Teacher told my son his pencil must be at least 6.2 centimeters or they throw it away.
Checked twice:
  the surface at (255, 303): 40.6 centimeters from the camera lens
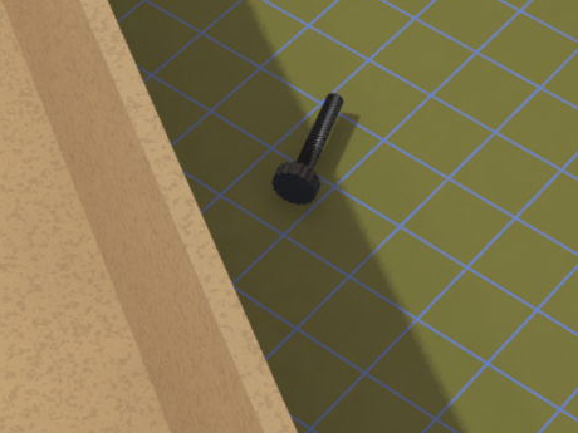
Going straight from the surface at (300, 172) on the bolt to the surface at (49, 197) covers 5.2 centimeters.
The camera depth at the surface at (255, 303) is 40.6 centimeters.
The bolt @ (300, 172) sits 41.6 centimeters from the camera.
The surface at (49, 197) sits 41.9 centimeters from the camera.
